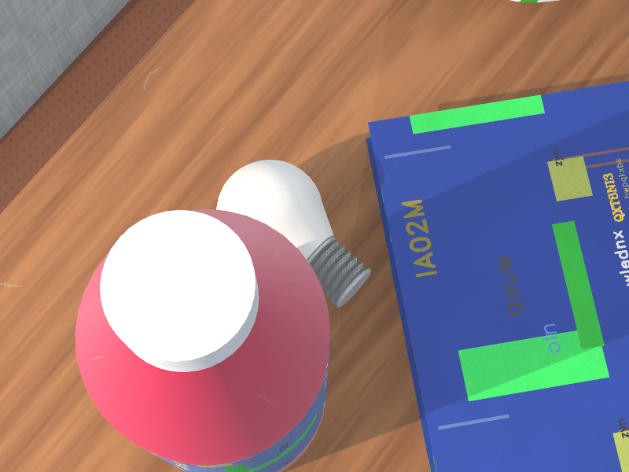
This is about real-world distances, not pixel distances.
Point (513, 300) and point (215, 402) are 149 mm apart.
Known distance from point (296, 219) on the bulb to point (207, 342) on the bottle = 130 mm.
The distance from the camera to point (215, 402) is 214 mm.
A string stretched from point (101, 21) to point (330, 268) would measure 737 mm.
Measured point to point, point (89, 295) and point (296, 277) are 45 mm apart.
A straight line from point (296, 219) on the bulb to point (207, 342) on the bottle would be 130 mm long.
